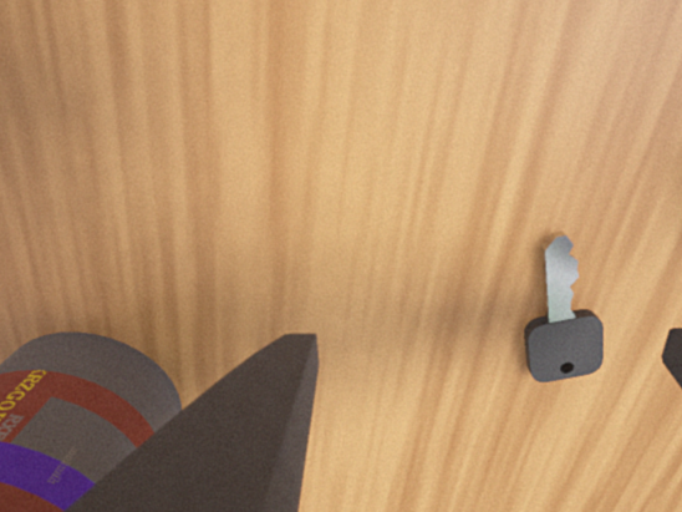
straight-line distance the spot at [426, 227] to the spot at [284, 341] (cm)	4.3
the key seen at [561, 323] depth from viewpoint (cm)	10.9
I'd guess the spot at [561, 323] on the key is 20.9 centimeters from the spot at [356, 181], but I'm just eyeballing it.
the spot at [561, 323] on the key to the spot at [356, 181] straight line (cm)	6.5
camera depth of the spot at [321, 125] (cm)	9.4
